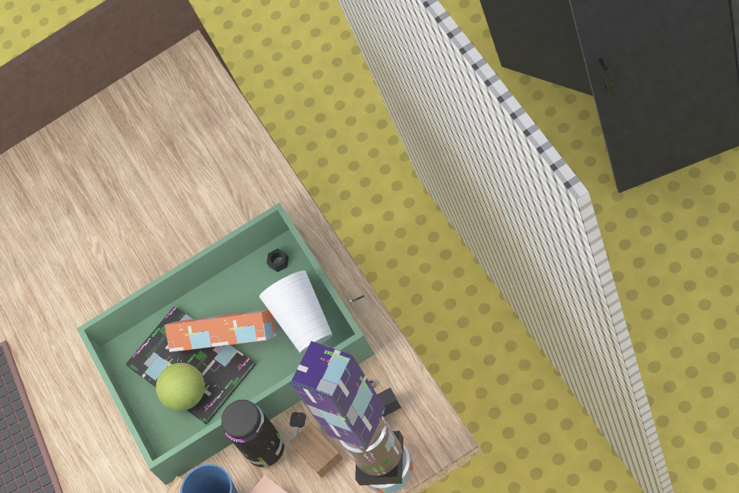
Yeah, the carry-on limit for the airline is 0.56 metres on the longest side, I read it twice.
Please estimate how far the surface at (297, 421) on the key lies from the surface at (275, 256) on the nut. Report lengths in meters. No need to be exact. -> 0.3 metres.
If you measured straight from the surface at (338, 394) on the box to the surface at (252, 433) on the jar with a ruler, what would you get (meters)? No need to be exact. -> 0.3 metres.
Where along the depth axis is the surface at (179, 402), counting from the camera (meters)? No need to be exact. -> 2.8 metres.
